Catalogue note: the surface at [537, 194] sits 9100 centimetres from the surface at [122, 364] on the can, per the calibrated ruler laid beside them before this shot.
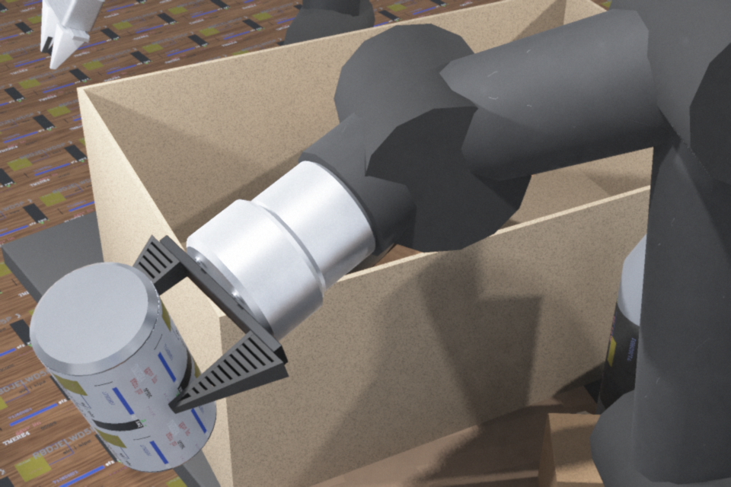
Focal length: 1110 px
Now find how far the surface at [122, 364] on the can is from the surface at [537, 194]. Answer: That 9100 centimetres doesn't fit this picture. I'd estimate 89.7 centimetres.
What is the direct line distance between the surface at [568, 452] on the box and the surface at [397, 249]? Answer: Approx. 22.8 centimetres.
